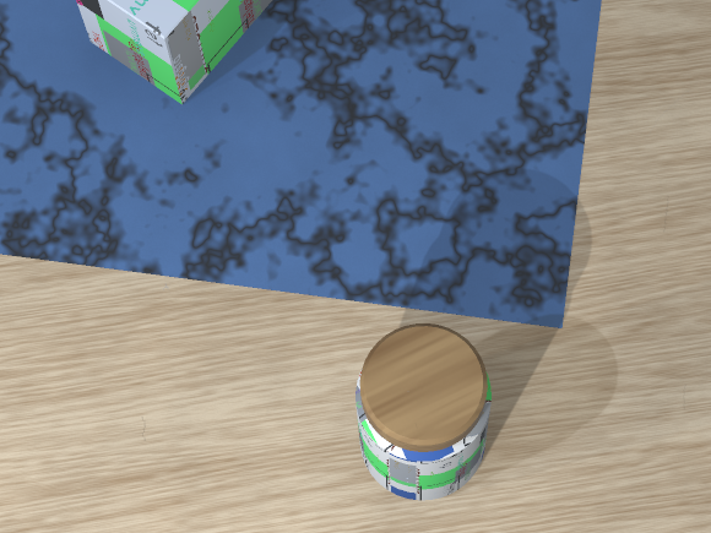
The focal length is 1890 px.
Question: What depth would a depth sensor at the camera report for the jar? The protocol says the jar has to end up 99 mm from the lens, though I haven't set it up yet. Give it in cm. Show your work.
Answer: Physical span ≈ 5.7 cm
Edge pixels: (357, 411), (489, 411)
Apparent span = 489 - 357 = 132 px
Distance = focal length · physical span / apparent span = 1890 · 5.7 / 132 = 81.6 cm
